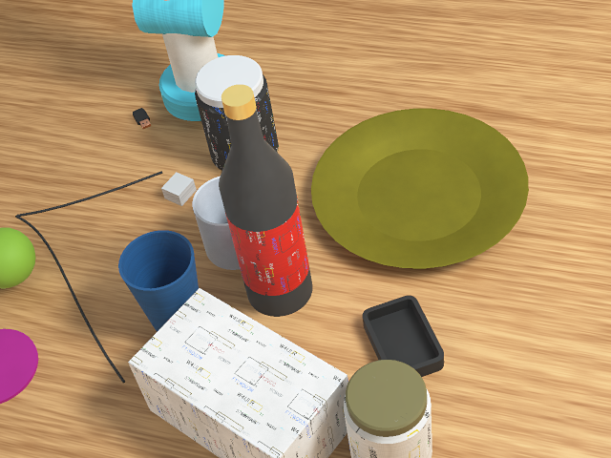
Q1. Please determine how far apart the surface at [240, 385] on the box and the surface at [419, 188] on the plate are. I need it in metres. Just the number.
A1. 0.384

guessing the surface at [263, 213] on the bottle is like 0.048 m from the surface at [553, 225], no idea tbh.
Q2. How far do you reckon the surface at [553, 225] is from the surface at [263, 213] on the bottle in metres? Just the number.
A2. 0.374

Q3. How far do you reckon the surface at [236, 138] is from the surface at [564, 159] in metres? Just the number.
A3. 0.477

